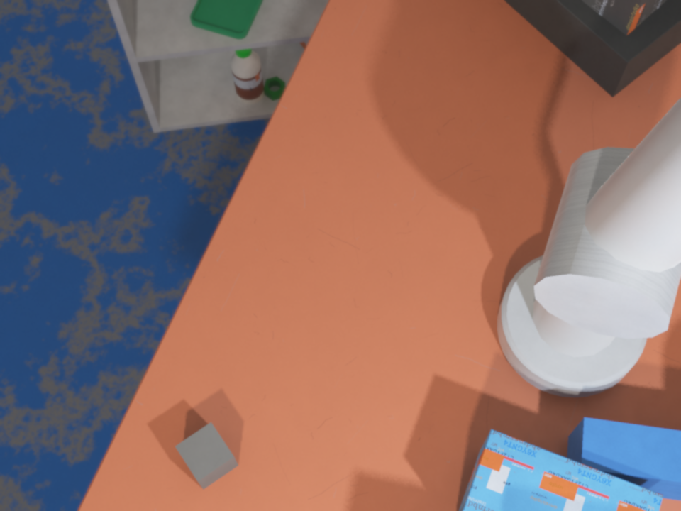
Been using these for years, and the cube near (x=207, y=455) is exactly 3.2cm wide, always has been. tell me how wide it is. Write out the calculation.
Real size ≈ 3.2 cm (your figure)
Answer: 3.2 cm
